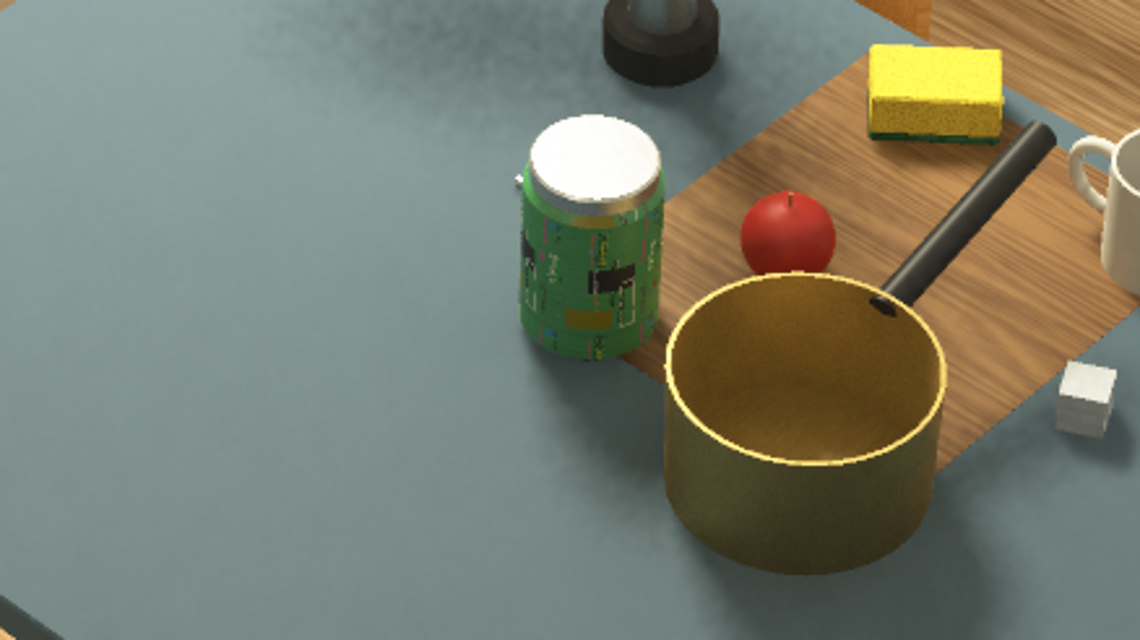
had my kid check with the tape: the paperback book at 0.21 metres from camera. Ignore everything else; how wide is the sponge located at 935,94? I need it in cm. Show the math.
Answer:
Distance ≈ 366.0 cm
Edge pixels: (867, 92), (1000, 97)
Apparent span = √((1000 - 867)² + (97 - 92)²) = 133 px
Focal length ≈ 5590 px
Actual span = distance × apparent span / focal length = 366.0 × 133 / 5590 = 8.7 cm
